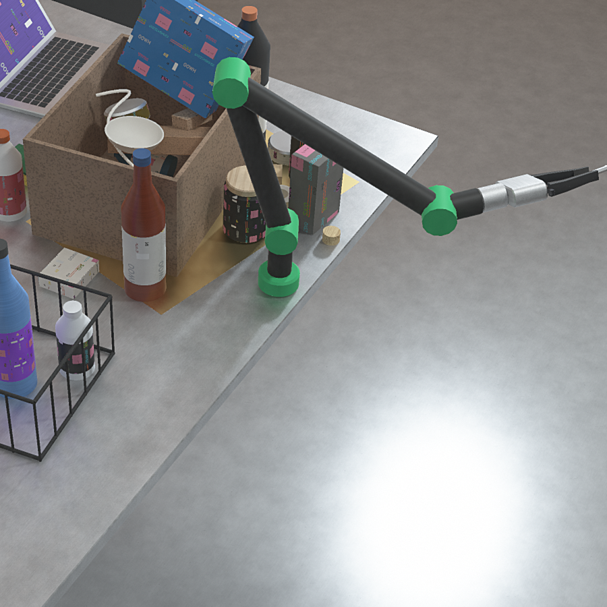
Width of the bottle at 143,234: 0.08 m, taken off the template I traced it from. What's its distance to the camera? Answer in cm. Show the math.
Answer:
Actual span = 8.0 cm, as given
Edges: (121, 225), (164, 224)
Apparent span = sqrt((164 - 121)**2 + (225 - 224)**2) = 43 px
Focal length ~ 1310 px
Depth = focal length * actual span / apparent span = 1310 * 8.0 / 43 = 243.7 cm
